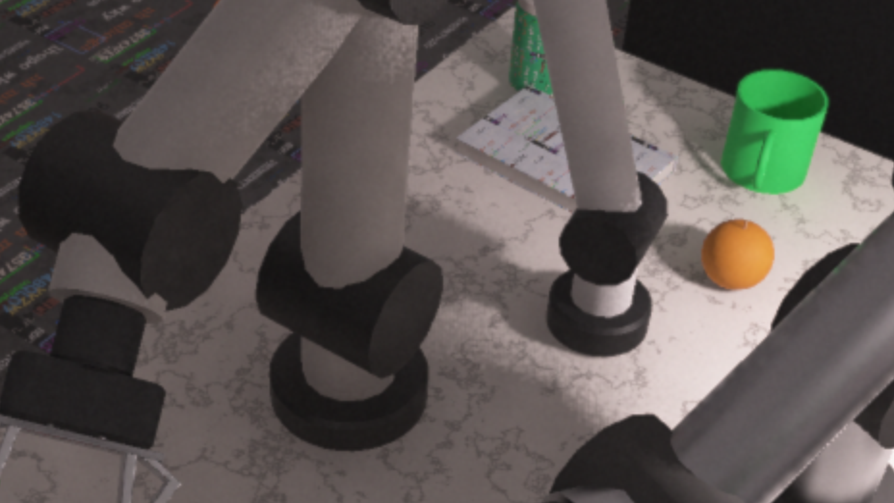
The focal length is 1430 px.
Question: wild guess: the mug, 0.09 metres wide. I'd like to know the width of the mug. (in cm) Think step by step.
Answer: Depth ~ 142.7 cm
Edges: (731, 121), (815, 142)
Apparent size = sqrt((815 - 731)**2 + (142 - 121)**2) = 87 px
Physical size = depth * apparent size / focal length = 142.7 * 87 / 1430 = 8.7 cm
